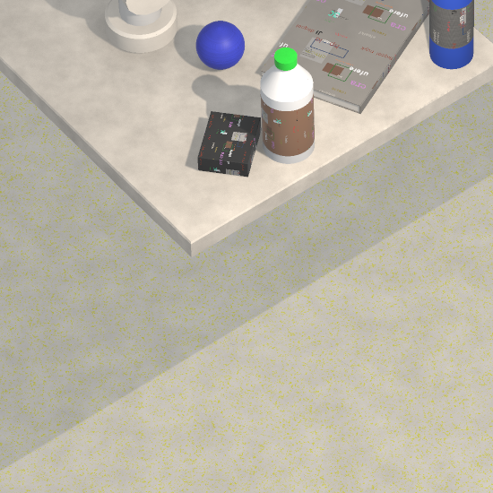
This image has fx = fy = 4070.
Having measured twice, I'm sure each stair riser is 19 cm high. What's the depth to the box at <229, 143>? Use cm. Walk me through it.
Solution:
Real span ~ 7.2 cm
Edges: (202, 140), (256, 147)
Span in the image = sqrt((256 - 202)**2 + (147 - 140)**2) = 54 px
Depth = focal length * real span / span in the image = 4070 * 7.2 / 54 = 542.7 cm
